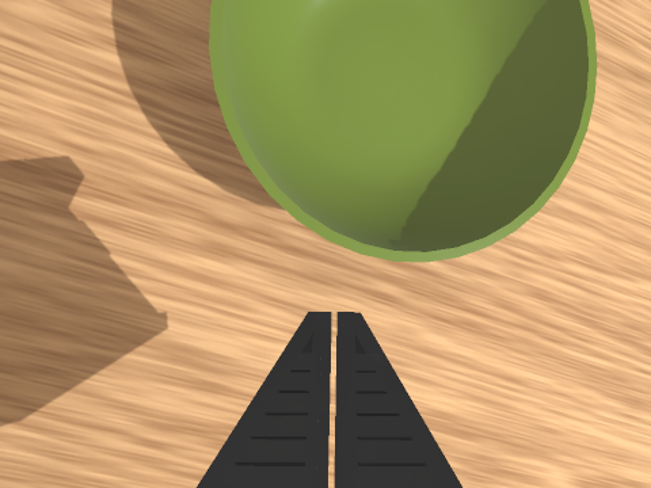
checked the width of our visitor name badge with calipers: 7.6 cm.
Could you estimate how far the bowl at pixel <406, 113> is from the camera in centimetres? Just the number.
17.5
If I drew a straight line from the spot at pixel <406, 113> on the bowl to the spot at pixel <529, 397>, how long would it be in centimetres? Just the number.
11.5
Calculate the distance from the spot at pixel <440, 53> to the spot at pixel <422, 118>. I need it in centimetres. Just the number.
2.3
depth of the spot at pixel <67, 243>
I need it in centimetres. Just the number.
16.1
